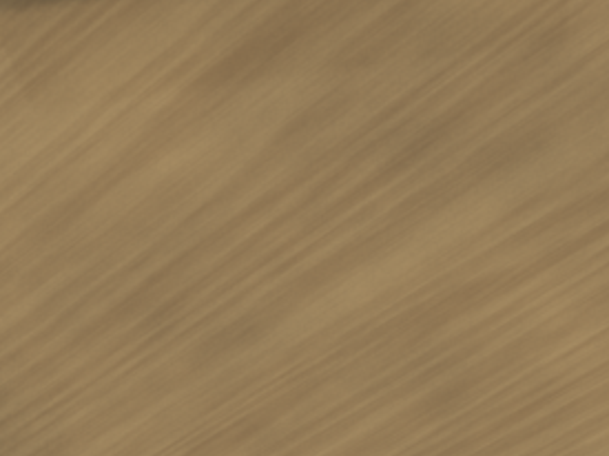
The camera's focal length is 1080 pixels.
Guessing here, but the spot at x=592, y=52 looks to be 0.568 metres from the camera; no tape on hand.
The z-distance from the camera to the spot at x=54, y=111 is 0.235 metres.
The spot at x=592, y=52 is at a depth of 0.248 metres.
